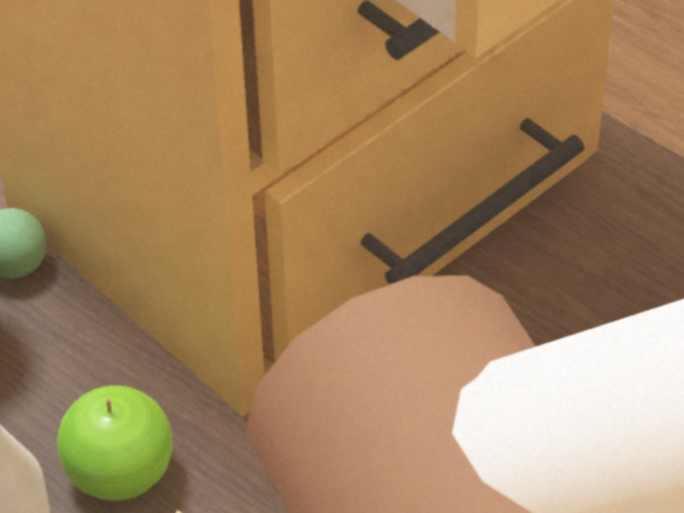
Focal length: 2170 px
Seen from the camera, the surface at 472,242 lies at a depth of 123 centimeters.
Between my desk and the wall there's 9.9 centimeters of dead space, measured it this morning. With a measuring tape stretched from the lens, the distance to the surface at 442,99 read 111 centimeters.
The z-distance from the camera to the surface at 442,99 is 111 centimeters.
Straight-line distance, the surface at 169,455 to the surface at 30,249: 16 centimeters.
